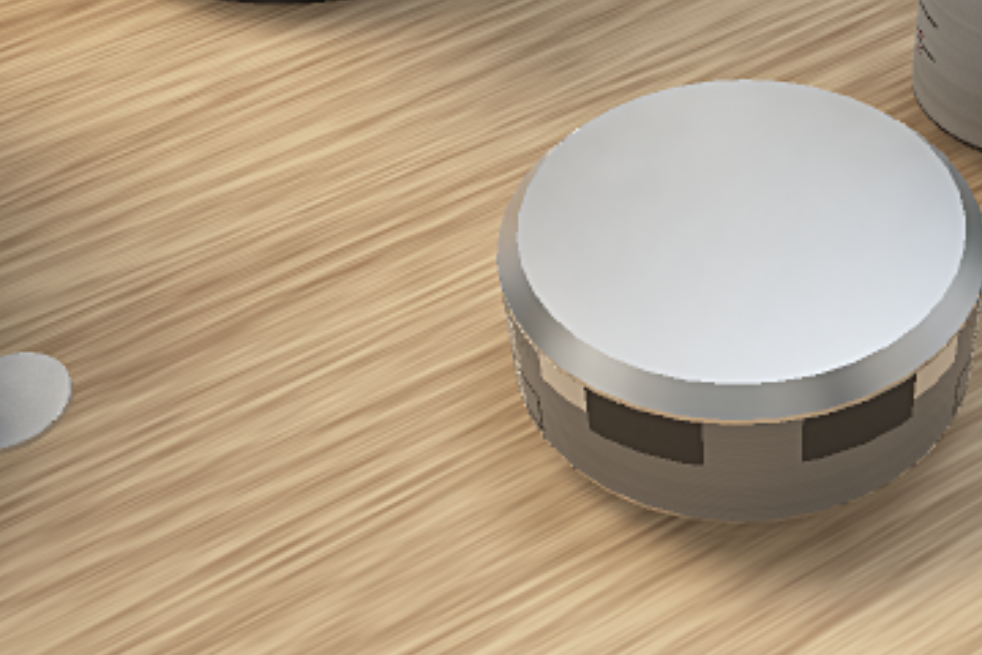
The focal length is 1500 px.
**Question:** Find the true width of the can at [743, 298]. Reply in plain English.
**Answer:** For the can at [743, 298], the width is 0.079 meters.

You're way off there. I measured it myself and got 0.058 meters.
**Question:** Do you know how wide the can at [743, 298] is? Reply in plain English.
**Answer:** For the can at [743, 298], the width is 0.058 meters.

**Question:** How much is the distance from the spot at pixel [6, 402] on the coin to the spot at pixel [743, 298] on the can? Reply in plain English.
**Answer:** In the real scene, the spot at pixel [6, 402] on the coin and the spot at pixel [743, 298] on the can are separated by 0.107 meters, point to point.

